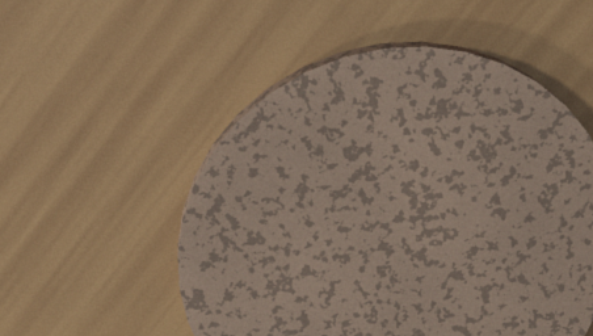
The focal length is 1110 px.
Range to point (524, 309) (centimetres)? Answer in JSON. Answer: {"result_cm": 25.1}
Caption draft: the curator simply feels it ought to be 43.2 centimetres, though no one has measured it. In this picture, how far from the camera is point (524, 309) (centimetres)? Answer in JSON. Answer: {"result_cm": 25.1}
